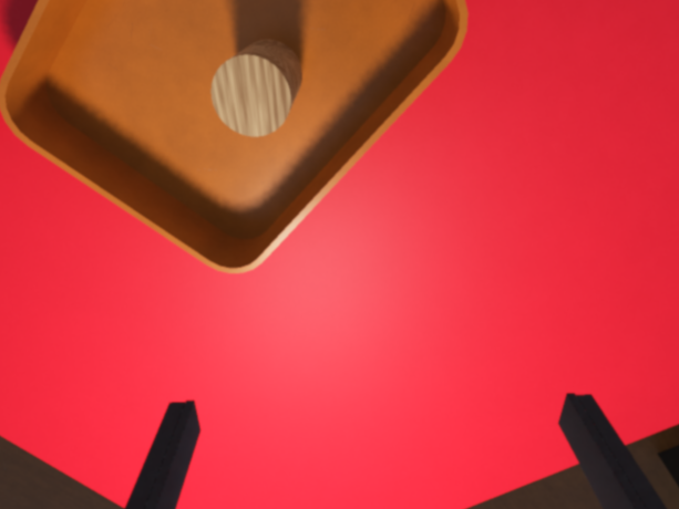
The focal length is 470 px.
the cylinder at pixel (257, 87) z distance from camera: 25.7cm
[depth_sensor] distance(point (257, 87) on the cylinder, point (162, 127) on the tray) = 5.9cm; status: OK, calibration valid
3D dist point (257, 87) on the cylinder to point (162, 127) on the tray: 5.9cm
